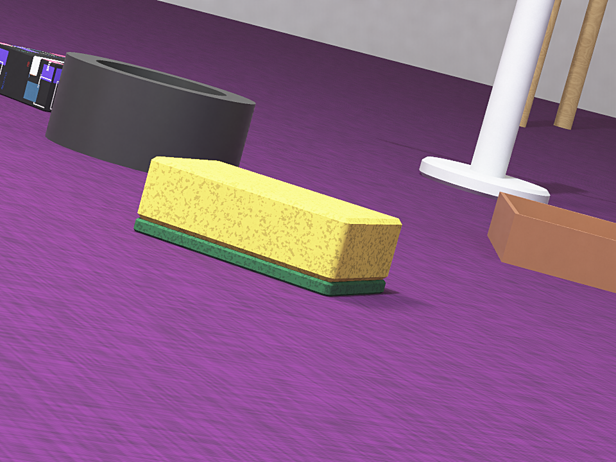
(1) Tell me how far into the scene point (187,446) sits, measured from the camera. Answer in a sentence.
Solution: It's roughly 0.554 meters from the lens.
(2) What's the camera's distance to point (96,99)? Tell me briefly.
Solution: 1.157 meters from the camera.
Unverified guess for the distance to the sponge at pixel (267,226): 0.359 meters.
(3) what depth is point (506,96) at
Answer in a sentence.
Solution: I'd estimate 1.634 meters.
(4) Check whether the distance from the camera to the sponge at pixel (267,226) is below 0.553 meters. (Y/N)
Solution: N
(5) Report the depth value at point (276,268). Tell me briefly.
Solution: Somewhere near 0.89 meters.
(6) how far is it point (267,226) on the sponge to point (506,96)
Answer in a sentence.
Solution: It comes to 0.768 meters.
